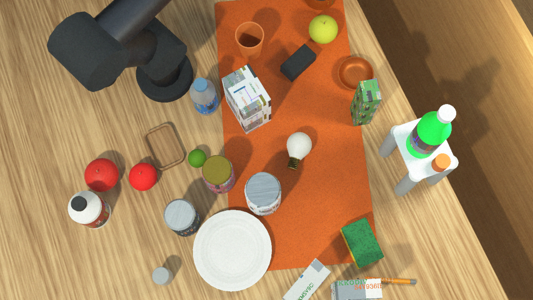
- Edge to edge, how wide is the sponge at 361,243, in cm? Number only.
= 6
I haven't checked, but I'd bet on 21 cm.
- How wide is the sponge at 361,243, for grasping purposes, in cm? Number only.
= 6
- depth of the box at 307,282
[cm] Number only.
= 131
